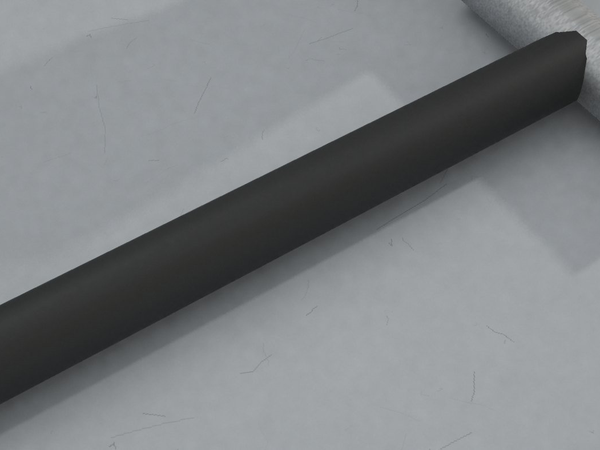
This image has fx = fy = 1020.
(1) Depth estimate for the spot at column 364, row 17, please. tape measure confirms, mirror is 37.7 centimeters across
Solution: 39.1 centimeters
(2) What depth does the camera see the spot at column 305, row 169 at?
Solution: 31 centimeters
